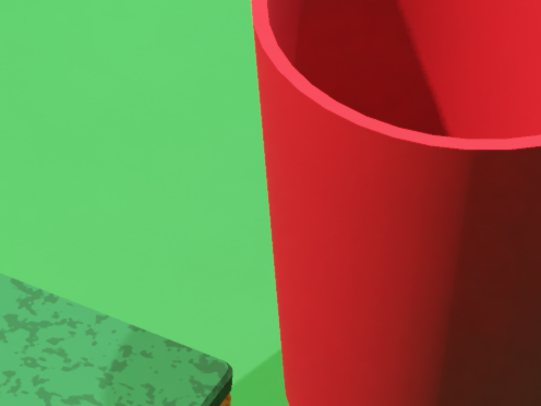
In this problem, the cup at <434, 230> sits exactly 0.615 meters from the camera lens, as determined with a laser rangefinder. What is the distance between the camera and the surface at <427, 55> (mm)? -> That's 670 millimetres.
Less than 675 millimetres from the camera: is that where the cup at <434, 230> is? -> yep
